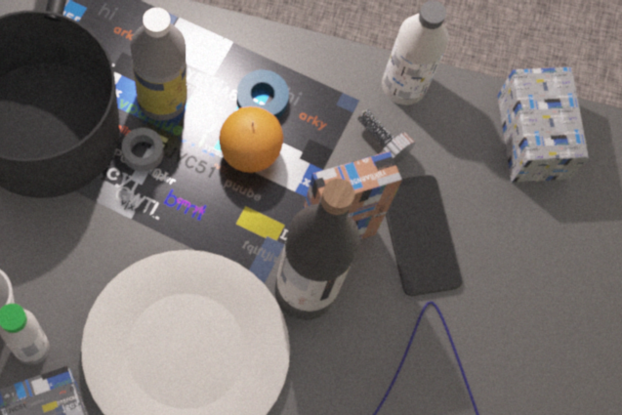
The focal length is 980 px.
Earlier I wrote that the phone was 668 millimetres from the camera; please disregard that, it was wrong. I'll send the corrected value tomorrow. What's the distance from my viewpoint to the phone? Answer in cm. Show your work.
Physical size ≈ 15.3 cm
Edges: (407, 178), (434, 292)
Size in pixels = √((434 − 407)² + (292 − 178)²) = 117 px
Depth = focal length × physical size ÷ size in pixels = 980 × 15.3 ÷ 117 = 128.2 cm
